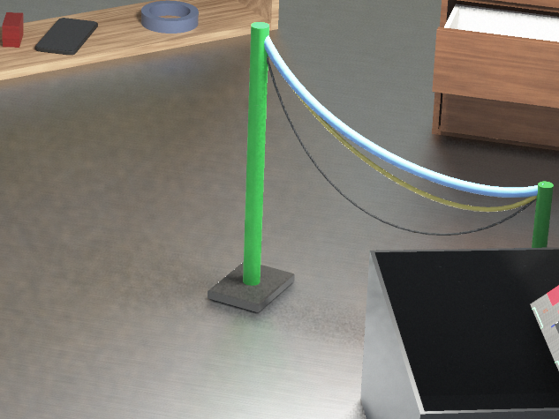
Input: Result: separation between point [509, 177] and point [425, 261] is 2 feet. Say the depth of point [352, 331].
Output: About 8 feet.
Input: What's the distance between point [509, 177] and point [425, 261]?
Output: 2 feet.
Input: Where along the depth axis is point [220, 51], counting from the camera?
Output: About 10.4 feet.
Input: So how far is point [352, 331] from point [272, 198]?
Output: About 1.1 feet.
